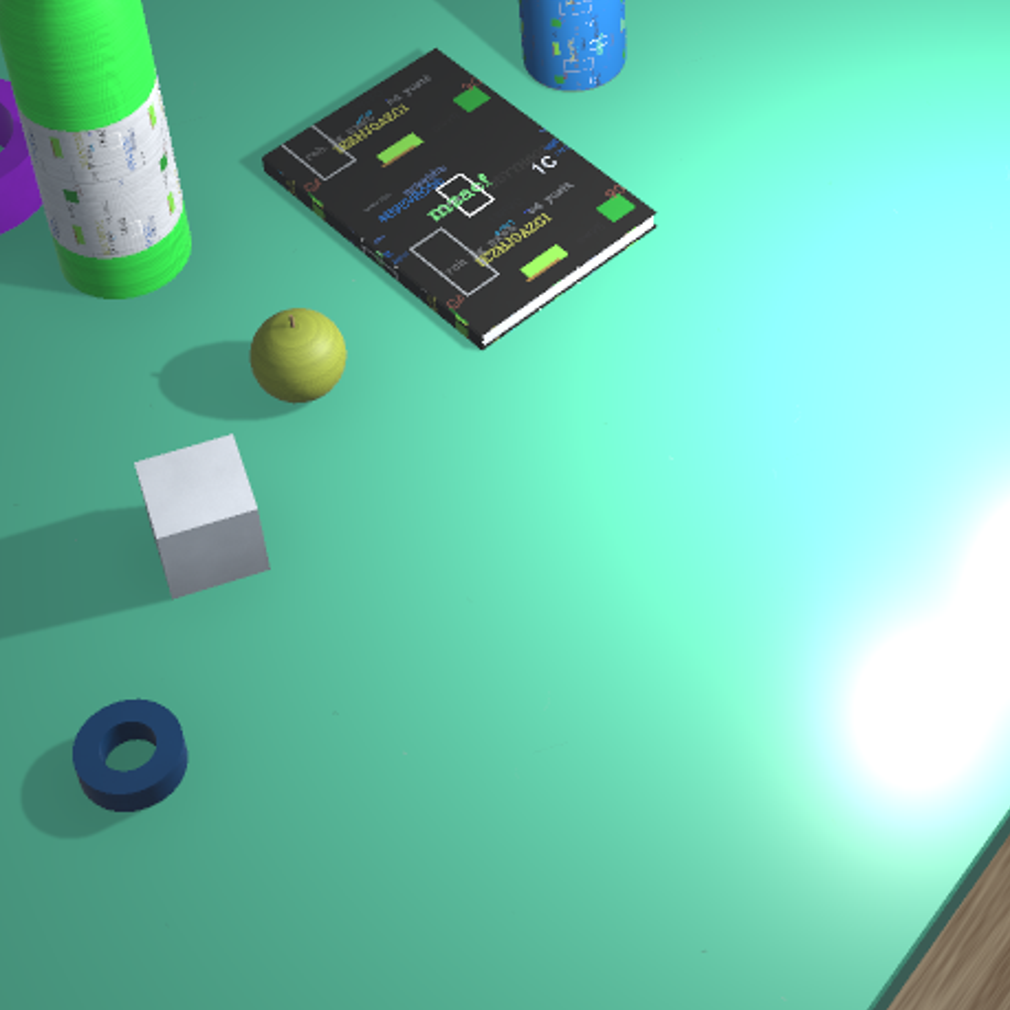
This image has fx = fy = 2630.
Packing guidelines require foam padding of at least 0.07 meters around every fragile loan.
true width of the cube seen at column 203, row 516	0.06 meters.
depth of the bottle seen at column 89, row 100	1.6 meters.
